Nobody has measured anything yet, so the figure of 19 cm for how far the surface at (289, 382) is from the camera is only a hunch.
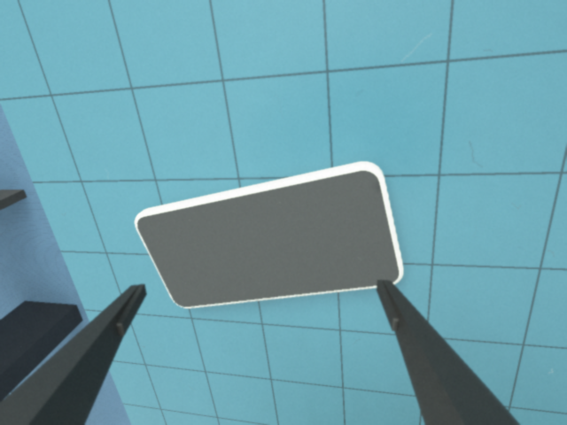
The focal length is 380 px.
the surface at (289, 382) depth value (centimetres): 28
